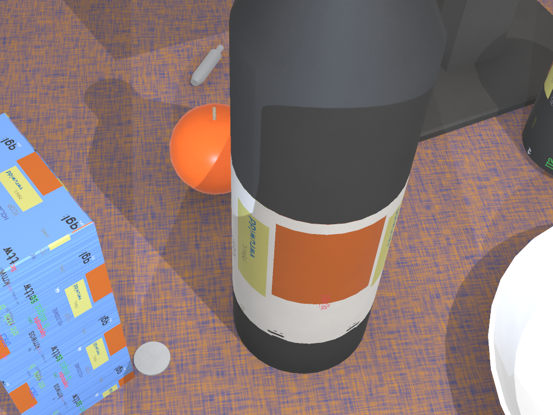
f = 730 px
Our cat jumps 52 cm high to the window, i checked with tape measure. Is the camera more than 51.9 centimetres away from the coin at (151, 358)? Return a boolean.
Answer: false
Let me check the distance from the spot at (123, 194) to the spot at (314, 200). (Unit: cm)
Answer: about 25.2 centimetres
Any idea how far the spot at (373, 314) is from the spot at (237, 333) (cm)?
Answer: about 9 centimetres
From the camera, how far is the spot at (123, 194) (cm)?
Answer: about 53.1 centimetres
